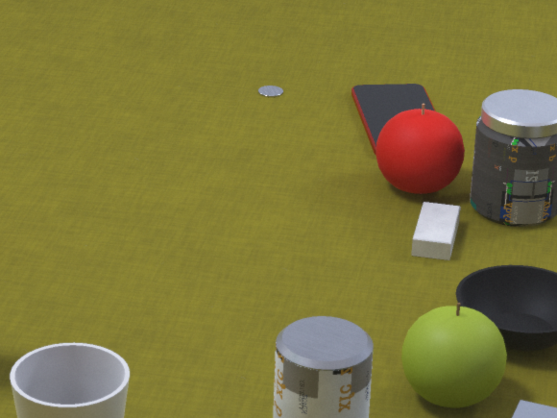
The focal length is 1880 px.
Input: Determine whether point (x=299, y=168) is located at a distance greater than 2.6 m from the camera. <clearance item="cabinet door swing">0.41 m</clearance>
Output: Nope.
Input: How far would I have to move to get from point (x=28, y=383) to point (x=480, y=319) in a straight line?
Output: 0.34 m.
